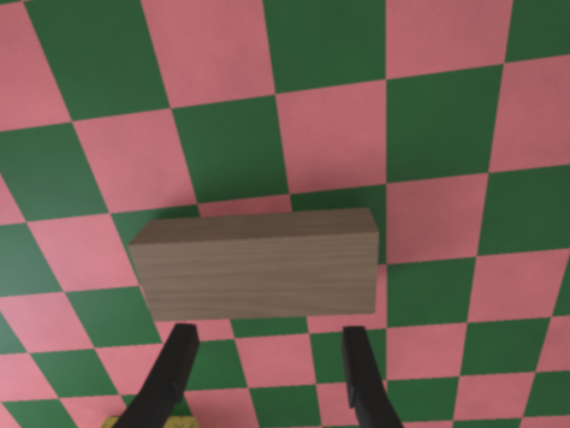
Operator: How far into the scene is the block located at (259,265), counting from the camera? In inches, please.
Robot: Somewhere near 5.6 inches.
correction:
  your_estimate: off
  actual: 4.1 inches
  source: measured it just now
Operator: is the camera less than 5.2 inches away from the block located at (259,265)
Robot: Yep.
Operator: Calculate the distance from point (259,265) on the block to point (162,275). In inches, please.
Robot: 1.3 inches
